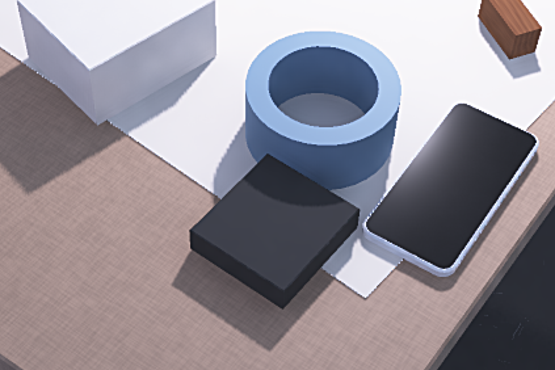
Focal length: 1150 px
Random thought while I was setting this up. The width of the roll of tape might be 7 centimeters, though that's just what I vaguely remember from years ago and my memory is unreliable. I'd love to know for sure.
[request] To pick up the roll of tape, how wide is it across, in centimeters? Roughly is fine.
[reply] about 10 centimeters
